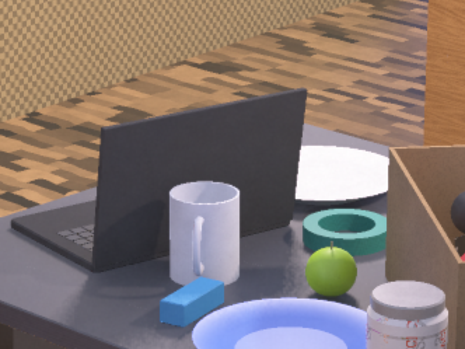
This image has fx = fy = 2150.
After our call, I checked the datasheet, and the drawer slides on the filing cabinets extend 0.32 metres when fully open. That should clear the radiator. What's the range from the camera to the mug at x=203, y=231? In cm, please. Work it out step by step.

Real span: about 8.4 cm
Opposite edges: (170, 234), (238, 234)
Span in the image = 238 - 170 = 68 px
Depth = focal length * real span / span in the image = 2150 * 8.4 / 68 = 265.6 cm
